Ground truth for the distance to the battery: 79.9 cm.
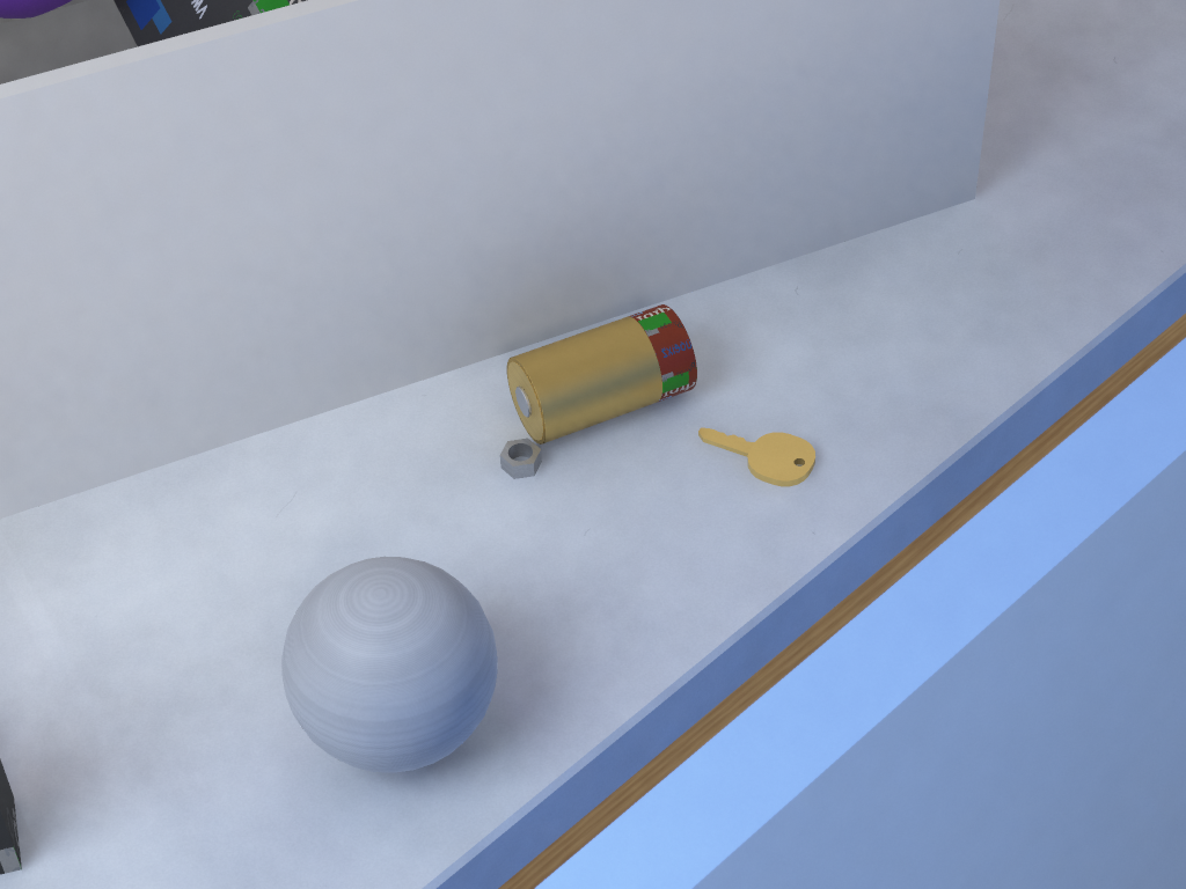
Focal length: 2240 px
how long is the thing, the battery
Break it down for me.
Distance from the camera = 79.9 cm (as stated)
Edges: (514, 404), (690, 343)
Size in the image = √((690 − 514)² + (404 − 343)²) = 186 px
True size = distance from the camera × size in the image / focal length = 79.9 × 186 / 2240 = 6.6 cm
